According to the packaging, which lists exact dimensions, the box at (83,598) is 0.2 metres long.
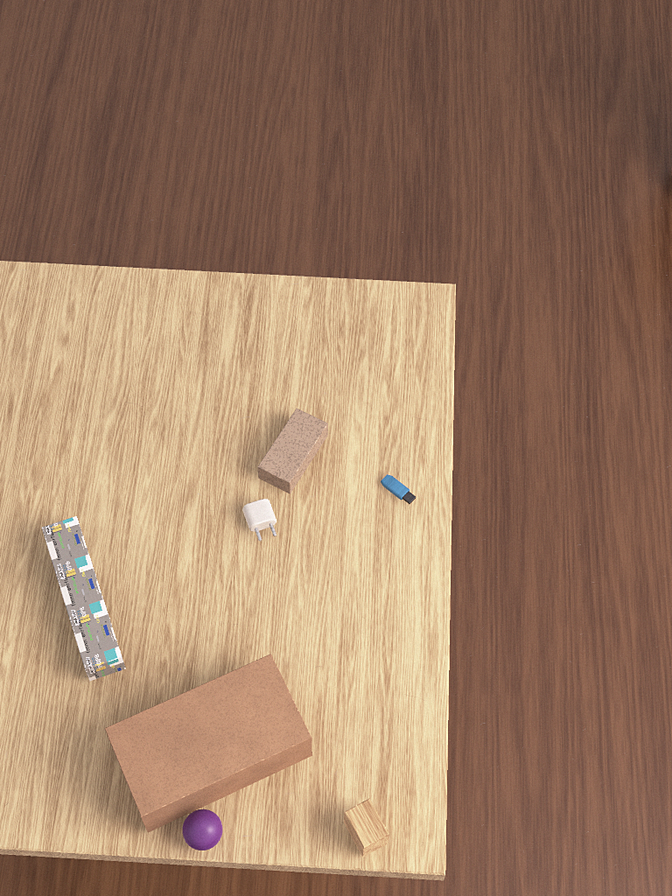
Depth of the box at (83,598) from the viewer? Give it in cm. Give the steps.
Real size = 20.0 cm (given)
Edges: (58, 521), (107, 675)
Size in pixels = sqrt((107 - 58)^2 + (675 - 521)^2) = 162 px
Focal length: about 1390 px
Depth = focal length * real size / size in pixels = 1390 * 20.0 / 162 = 171.6 cm
